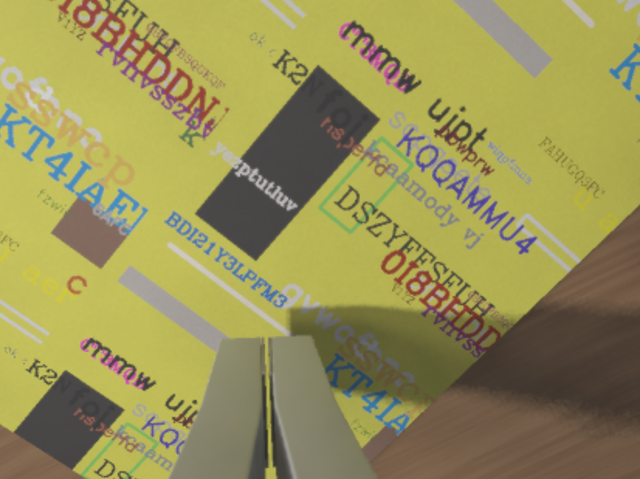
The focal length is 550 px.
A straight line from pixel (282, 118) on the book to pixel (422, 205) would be 39 mm long.
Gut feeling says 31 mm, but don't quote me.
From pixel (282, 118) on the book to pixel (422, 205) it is 39 mm.
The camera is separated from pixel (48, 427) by 143 mm.
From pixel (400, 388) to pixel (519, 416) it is 44 mm.
